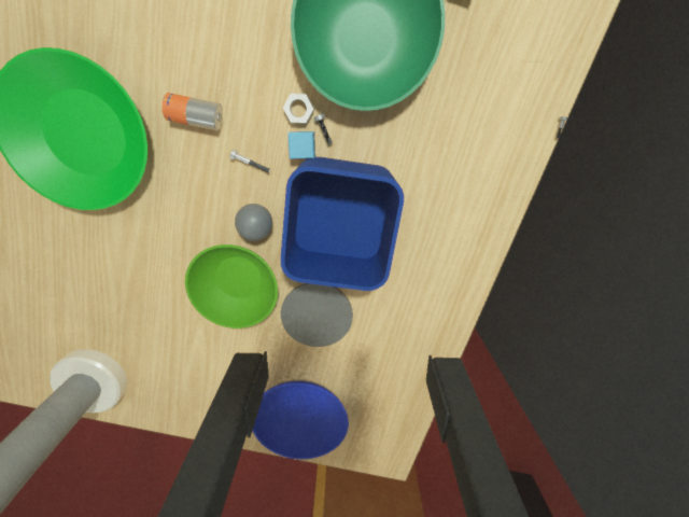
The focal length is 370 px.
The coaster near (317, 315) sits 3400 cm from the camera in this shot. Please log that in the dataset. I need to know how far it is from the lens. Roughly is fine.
It looks closer to 45 cm, so I'd double-check that 3400 cm.
